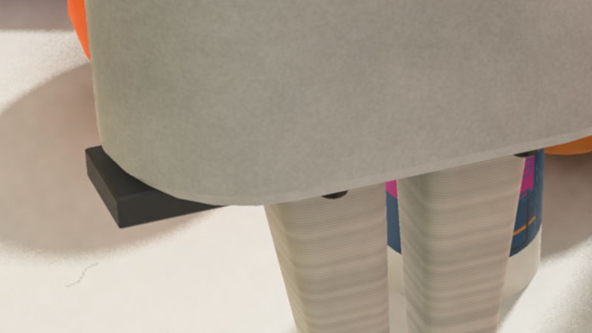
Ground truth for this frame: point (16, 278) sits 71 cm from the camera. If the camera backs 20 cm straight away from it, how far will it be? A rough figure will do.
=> That comes to 91 cm.
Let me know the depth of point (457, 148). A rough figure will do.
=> Depth: 40 cm.
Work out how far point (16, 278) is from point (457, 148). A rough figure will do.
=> Straight line: 32 cm.
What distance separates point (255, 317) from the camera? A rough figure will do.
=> The depth is 70 cm.
